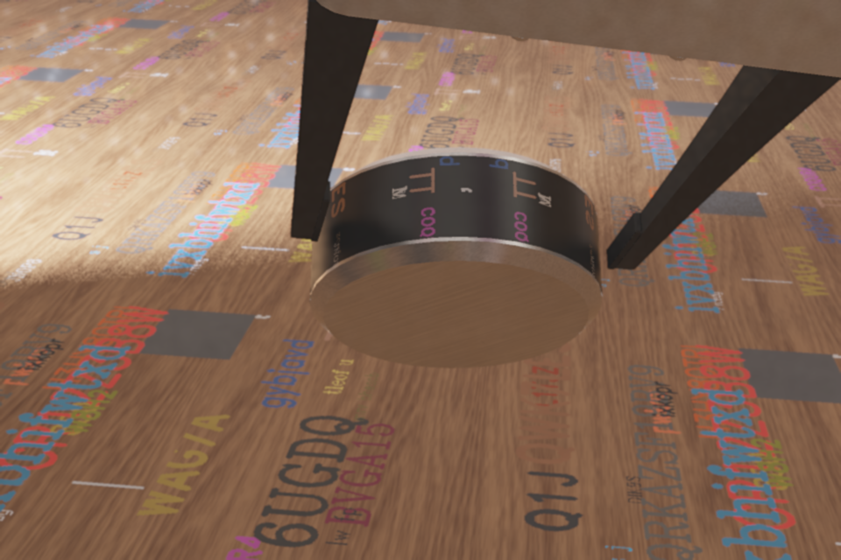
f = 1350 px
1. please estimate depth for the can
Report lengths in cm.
Looks like 35.8 cm.
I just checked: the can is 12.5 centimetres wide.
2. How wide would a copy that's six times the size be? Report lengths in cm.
That comes to 75 cm.
